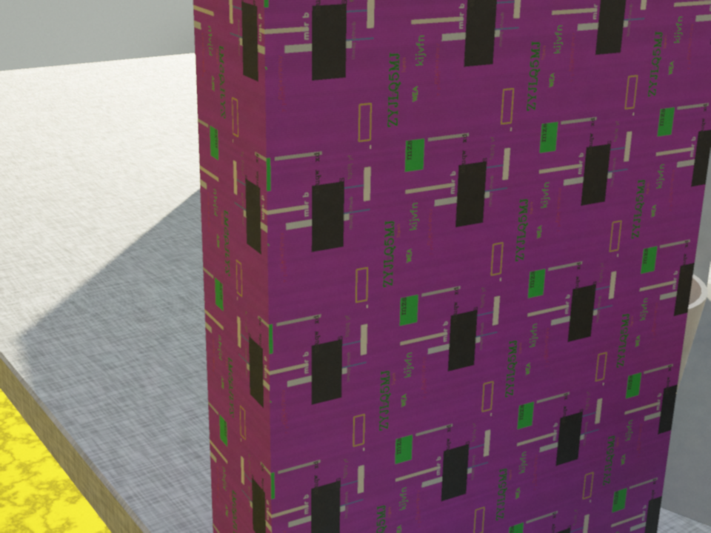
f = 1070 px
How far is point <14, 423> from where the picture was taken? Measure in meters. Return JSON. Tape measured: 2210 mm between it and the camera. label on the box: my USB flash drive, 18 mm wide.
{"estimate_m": 2.21}
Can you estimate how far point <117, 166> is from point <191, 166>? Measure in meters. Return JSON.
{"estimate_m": 0.084}
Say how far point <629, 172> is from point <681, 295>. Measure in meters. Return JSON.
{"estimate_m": 0.078}
